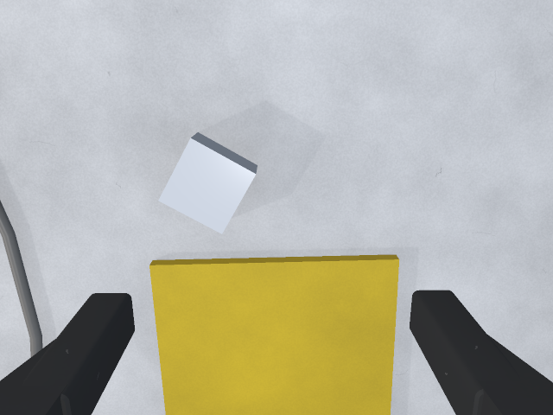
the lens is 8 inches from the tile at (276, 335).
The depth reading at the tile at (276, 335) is 8 inches.
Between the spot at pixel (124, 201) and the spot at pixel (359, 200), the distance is 4 inches.
